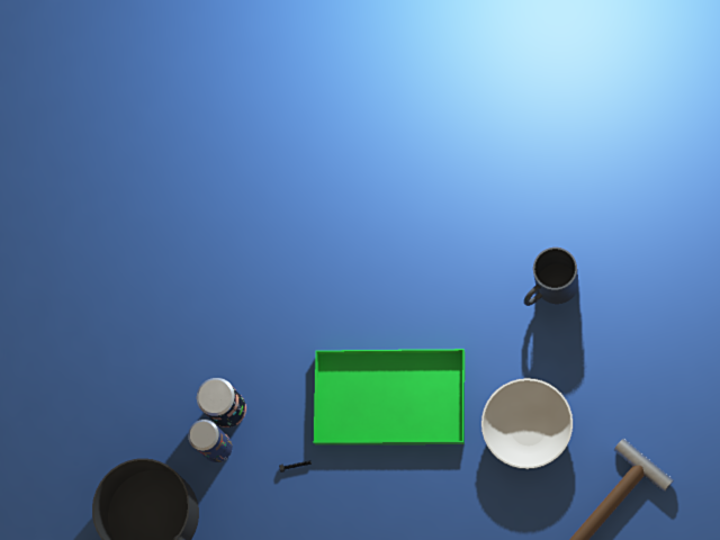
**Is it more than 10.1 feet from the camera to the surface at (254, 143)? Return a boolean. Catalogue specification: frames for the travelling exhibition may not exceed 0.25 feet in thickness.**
True.

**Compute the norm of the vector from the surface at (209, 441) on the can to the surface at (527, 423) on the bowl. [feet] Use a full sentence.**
Between the surface at (209, 441) on the can and the surface at (527, 423) on the bowl, the distance is 1.8 feet.

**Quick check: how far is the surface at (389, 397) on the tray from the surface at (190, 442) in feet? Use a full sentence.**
As the crow flies, the surface at (389, 397) on the tray to the surface at (190, 442) is 1.2 feet.

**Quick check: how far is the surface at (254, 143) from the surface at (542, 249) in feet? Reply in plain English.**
Straight-line distance, the surface at (254, 143) to the surface at (542, 249): 1.8 feet.

